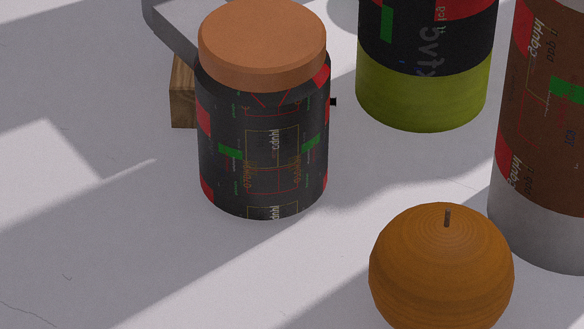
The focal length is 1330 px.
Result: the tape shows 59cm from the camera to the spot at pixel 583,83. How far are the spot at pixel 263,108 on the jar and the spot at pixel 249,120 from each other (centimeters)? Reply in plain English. Straight-line distance, the spot at pixel 263,108 on the jar to the spot at pixel 249,120: 1cm.
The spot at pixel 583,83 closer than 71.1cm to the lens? Yes
